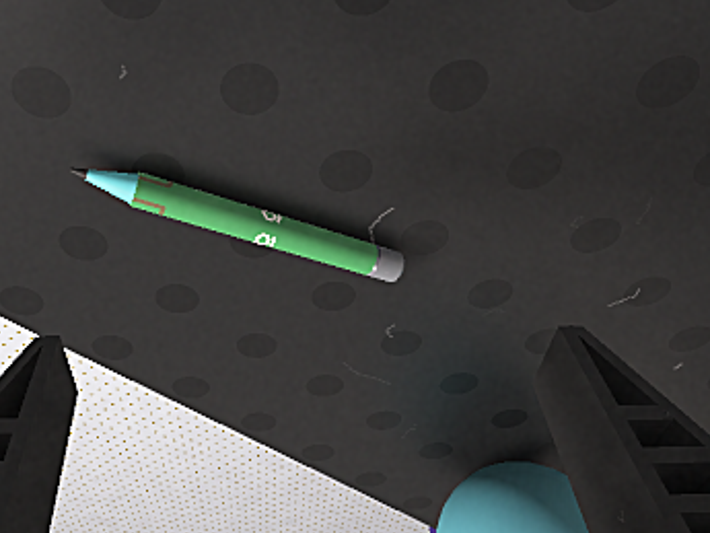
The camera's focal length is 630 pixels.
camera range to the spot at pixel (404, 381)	229 millimeters
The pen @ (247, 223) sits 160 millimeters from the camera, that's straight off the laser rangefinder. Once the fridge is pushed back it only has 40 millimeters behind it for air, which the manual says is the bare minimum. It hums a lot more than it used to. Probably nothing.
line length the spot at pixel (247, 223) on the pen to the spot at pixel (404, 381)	100 millimeters
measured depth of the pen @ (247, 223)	160 millimeters
